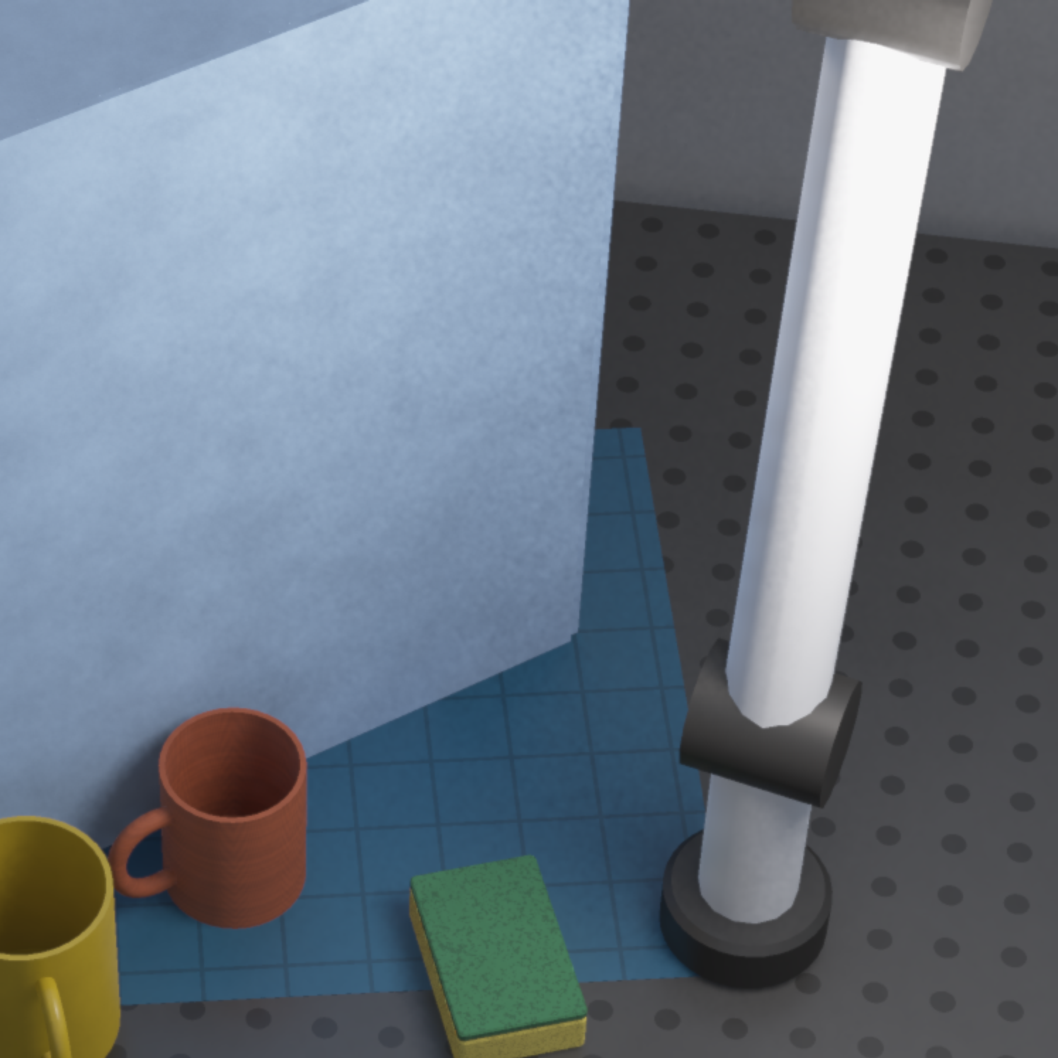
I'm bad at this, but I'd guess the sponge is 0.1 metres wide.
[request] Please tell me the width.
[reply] Edge to edge, the sponge spans 0.07 metres.
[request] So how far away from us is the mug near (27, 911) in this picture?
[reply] The mug near (27, 911) sits 2.01 metres from the camera.
